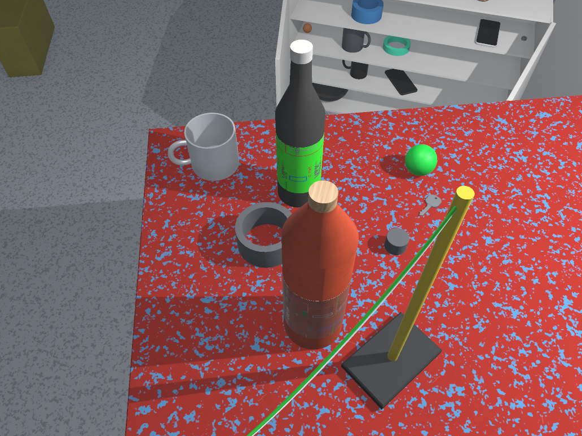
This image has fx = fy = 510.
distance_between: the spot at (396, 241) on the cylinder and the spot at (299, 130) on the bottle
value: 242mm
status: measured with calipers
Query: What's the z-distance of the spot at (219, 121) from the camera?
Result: 926mm.
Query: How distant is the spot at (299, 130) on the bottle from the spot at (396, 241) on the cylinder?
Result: 242mm.
